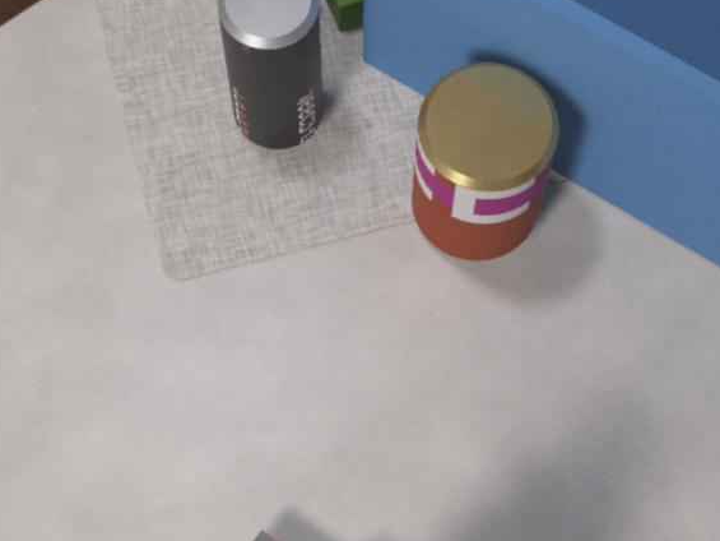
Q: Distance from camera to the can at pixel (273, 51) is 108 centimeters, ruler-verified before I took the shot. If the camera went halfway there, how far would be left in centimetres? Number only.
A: 54
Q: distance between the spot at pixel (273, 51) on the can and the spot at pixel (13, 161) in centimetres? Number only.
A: 24.7
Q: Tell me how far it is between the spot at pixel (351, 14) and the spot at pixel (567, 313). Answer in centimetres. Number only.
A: 26.5
